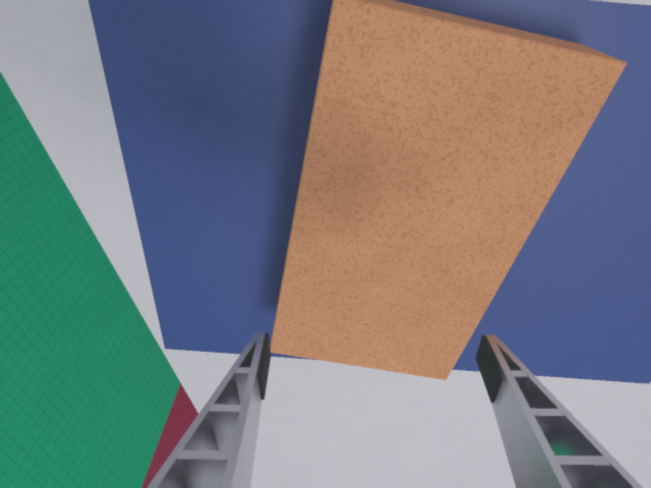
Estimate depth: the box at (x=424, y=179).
20.7 centimetres

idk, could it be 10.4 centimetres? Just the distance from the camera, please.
20.7 centimetres

